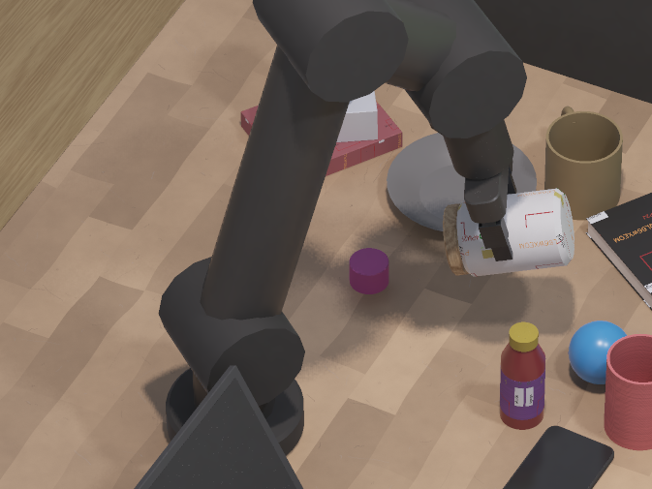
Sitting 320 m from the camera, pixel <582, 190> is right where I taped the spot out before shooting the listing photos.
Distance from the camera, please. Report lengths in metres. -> I think there's been a mix-up: it looks like 4.48 m, not 320 m.
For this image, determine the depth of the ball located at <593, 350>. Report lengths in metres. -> Approximately 4.29 m.
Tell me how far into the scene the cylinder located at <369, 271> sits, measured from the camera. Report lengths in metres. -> Roughly 4.42 m from the viewpoint.
